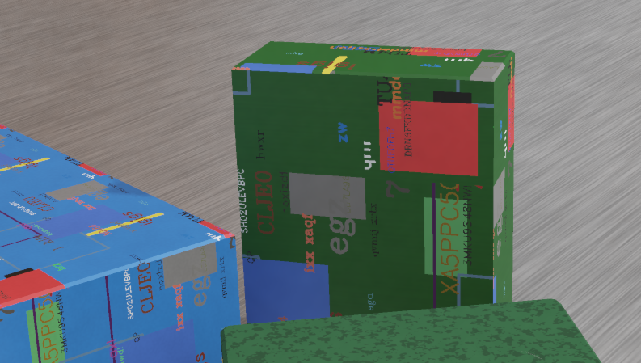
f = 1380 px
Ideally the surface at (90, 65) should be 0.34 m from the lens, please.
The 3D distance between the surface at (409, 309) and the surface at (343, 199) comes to 0.04 m.
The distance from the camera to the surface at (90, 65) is 0.76 m.
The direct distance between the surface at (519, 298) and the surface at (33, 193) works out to 0.16 m.
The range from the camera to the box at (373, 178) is 0.38 m.
